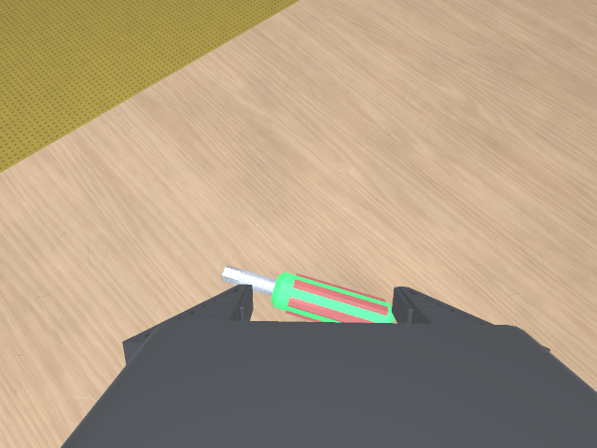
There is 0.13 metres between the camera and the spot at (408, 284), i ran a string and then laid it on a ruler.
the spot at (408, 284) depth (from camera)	0.13 metres
